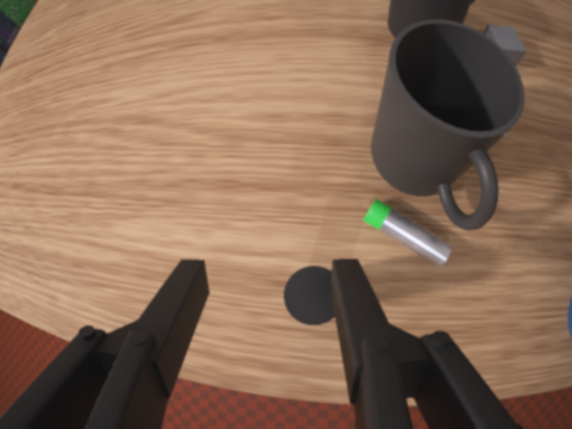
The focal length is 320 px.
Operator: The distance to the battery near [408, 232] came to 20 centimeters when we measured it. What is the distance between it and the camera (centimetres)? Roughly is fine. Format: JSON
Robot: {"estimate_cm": 20}
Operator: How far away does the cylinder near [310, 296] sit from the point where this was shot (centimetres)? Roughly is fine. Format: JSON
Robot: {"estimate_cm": 14}
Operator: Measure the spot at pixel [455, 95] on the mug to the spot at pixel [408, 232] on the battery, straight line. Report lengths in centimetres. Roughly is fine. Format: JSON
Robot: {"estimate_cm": 10}
